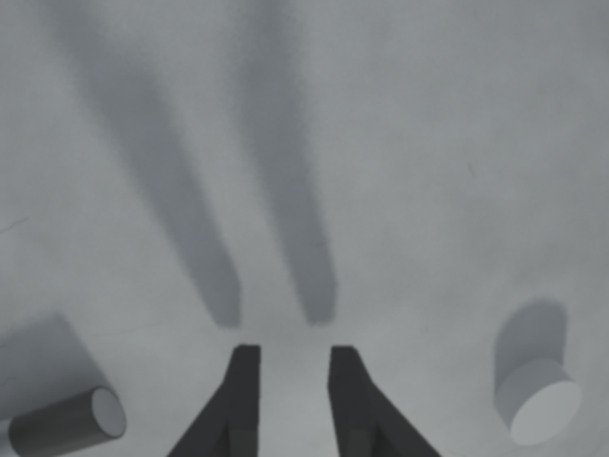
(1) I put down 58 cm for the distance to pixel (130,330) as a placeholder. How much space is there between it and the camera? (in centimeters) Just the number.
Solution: 15.4
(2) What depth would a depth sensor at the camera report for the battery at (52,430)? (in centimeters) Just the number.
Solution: 14.4
